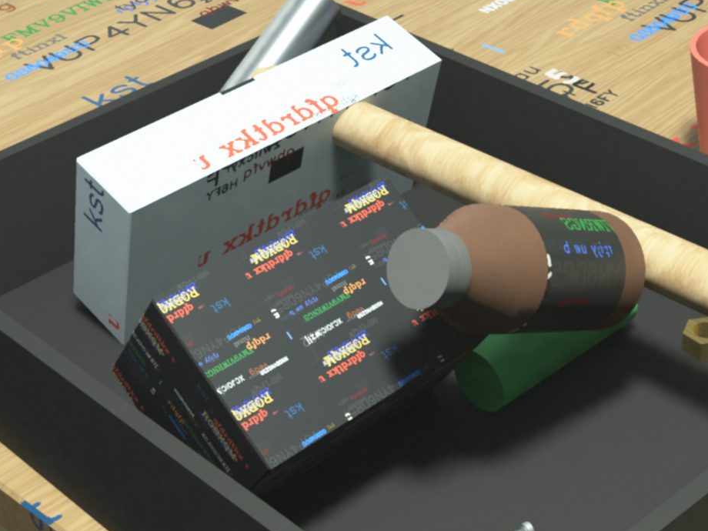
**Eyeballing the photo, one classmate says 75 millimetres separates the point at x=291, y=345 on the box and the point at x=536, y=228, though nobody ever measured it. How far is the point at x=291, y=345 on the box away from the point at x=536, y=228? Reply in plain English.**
Looks like 105 millimetres.

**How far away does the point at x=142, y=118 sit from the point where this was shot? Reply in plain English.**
It's roughly 849 millimetres from the lens.

